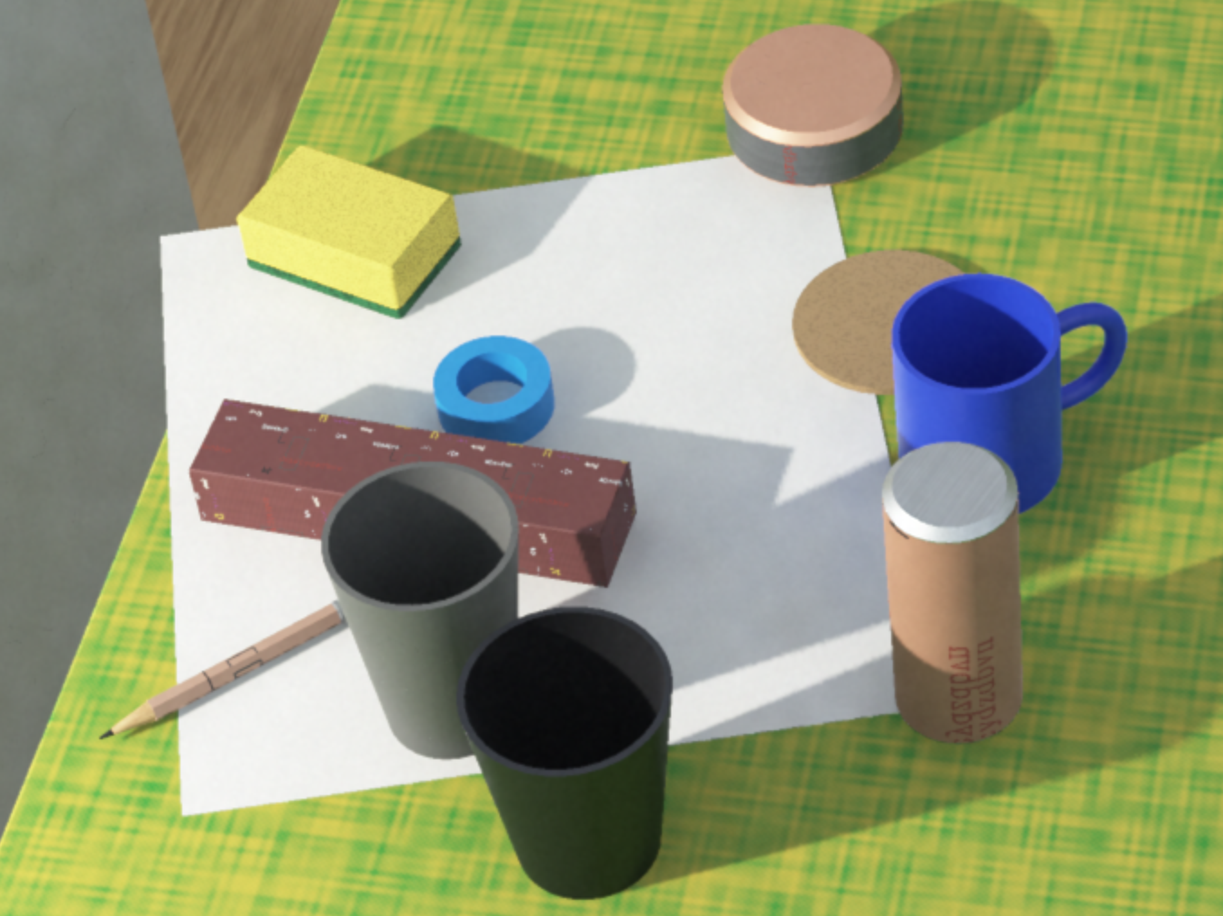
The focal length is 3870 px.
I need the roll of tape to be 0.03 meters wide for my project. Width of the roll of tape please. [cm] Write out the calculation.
Depth: about 172.8 cm
Edges: (433, 389), (552, 389)
Size in the image = 552 - 433 = 119 px
True size = depth * size in the image / focal length = 172.8 * 119 / 3870 = 5.3 cm
